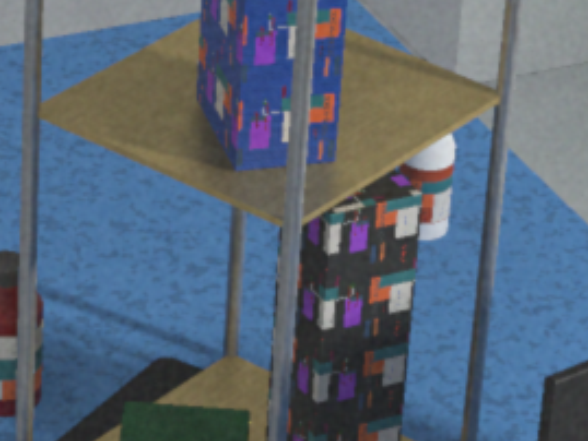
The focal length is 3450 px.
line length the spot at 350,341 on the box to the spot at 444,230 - 0.41 metres.
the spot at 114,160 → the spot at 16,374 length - 0.38 metres.
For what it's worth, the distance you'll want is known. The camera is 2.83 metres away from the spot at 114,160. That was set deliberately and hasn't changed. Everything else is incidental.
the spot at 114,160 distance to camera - 2.83 metres.
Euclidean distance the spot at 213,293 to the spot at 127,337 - 0.09 metres.
